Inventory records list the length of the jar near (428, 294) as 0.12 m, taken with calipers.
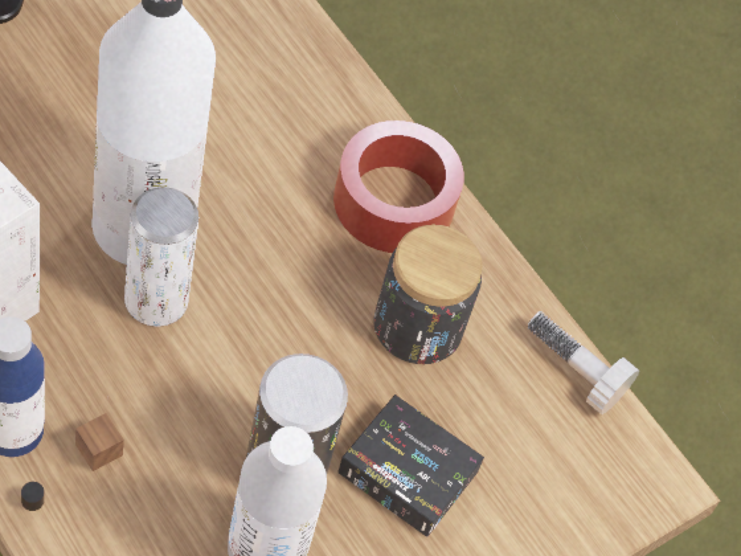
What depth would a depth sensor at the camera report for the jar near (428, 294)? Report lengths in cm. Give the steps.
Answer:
Physical span: about 12.0 cm (as stated)
Edges: (405, 361), (450, 228)
Span in pixels = sqrt((450 - 405)^2 + (361 - 228)^2) = 140 px
Focal length: about 1910 px
Distance from the camera = focal length * physical span / span in pixels = 1910 * 12.0 / 140 = 163.7 cm
